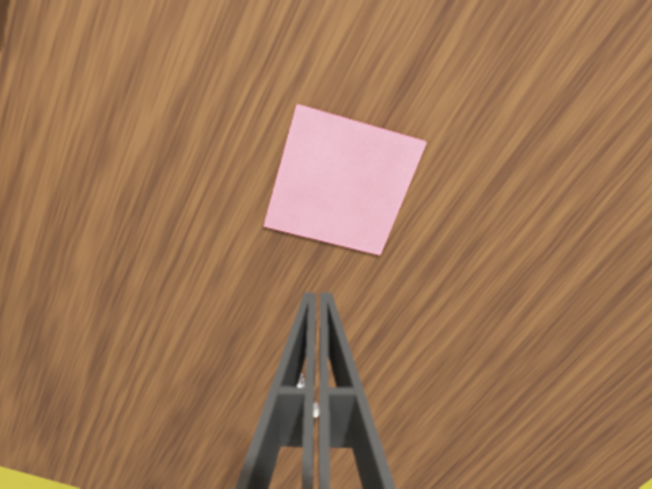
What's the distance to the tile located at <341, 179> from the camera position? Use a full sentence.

Measured from the camera, the tile located at <341, 179> is 0.227 m away.

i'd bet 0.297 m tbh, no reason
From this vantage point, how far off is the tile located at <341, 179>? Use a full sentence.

In camera coordinates, the tile located at <341, 179> has a depth of 0.227 m.

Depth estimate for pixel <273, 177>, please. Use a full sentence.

The distance between the lens and pixel <273, 177> is 0.228 m.

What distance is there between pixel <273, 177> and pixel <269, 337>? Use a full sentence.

Measured in 3D, the distance from pixel <273, 177> to pixel <269, 337> is 0.095 m.

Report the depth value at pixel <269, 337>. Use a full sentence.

Relative to the camera, pixel <269, 337> sits at a depth of 0.273 m.

